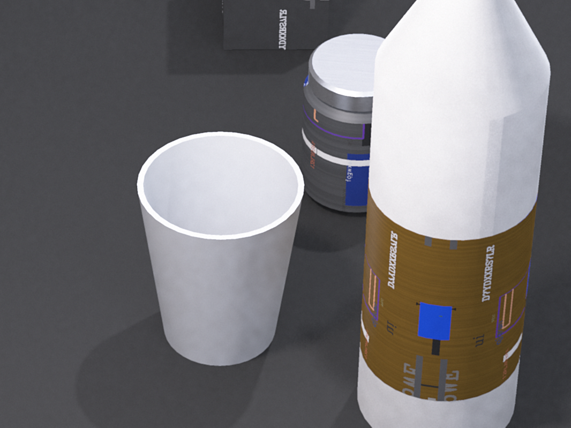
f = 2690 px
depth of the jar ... 1.57 m
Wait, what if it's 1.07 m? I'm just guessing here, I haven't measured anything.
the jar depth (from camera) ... 1.57 m
